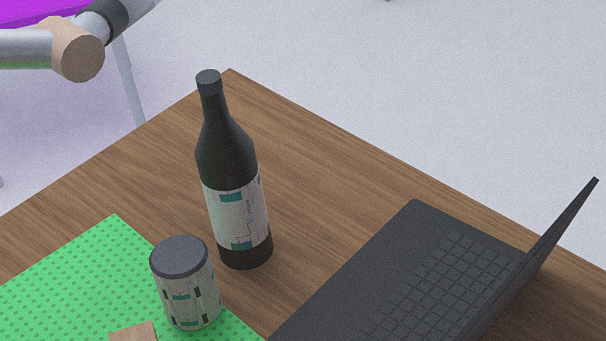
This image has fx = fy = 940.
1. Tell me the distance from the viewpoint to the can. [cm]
114.3
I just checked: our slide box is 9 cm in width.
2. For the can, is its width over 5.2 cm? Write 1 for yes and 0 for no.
1
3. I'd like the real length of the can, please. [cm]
12.5
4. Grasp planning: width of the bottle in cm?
7.4
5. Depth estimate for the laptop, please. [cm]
120
